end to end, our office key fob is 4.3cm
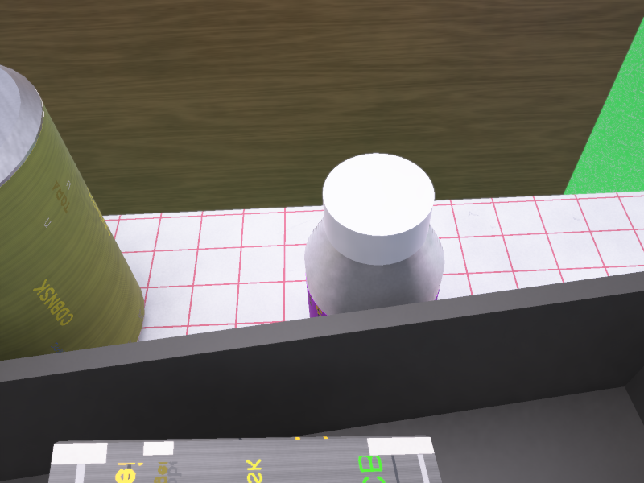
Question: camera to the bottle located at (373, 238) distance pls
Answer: 14.5cm

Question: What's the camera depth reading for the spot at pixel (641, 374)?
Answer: 19.9cm

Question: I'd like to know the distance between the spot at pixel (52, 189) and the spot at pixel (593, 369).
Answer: 18.2cm

